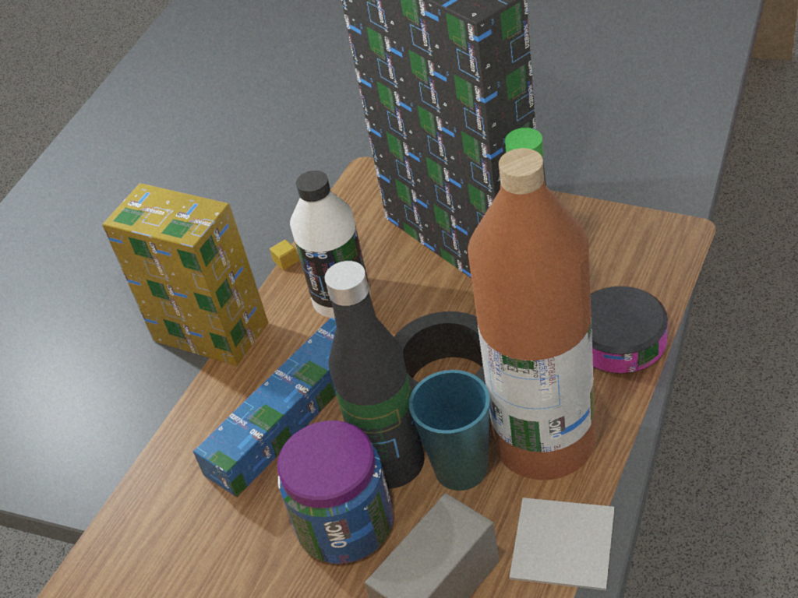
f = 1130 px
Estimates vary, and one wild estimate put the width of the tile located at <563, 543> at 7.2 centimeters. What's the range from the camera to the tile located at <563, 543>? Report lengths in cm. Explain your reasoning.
Actual size ≈ 7.5 cm
Endpoints: (516, 538), (609, 548)
Size in the image = sqrt((609 - 516)^2 + (548 - 538)^2) = 94 px
Depth = focal length * actual size / size in the image = 1130 * 7.5 / 94 = 90.2 cm
